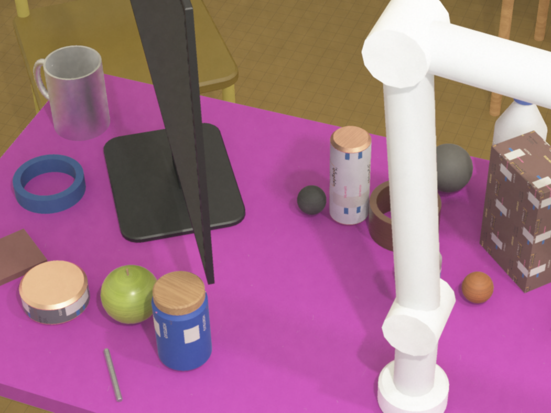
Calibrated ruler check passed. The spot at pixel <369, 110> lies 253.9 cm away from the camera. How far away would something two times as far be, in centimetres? 507.8 cm
